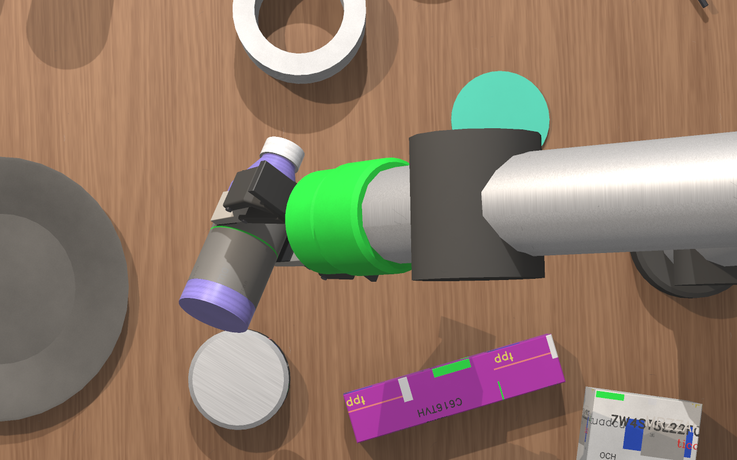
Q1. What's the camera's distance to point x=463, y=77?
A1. Relative to the camera, point x=463, y=77 sits at a depth of 134.1 centimeters.

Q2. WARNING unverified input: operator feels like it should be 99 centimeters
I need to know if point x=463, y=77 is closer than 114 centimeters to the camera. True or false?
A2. False

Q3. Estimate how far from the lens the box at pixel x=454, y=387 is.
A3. The camera depth at the box at pixel x=454, y=387 is 129 centimeters.

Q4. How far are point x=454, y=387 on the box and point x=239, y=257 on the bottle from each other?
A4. The Euclidean distance from point x=454, y=387 on the box to point x=239, y=257 on the bottle measures 30.8 centimeters.

